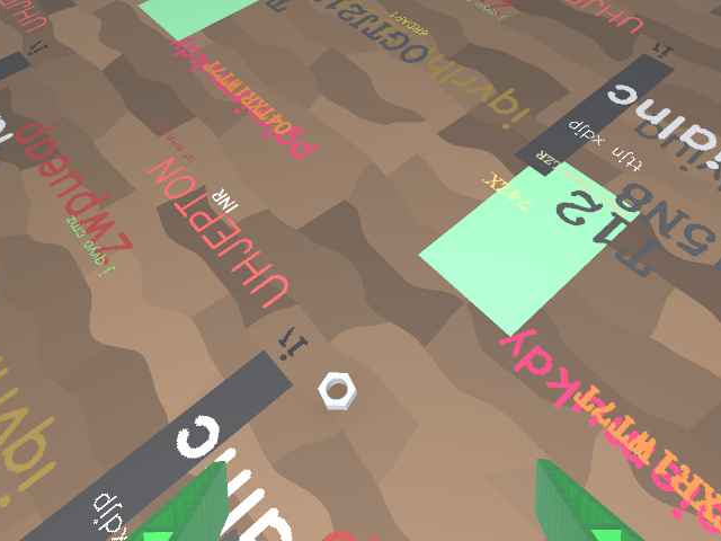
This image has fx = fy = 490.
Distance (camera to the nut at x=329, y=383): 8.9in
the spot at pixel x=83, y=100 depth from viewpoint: 13.6in
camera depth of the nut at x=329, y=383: 8.9in
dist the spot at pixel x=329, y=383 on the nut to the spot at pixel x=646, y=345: 6in
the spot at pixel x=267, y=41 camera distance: 14.5in
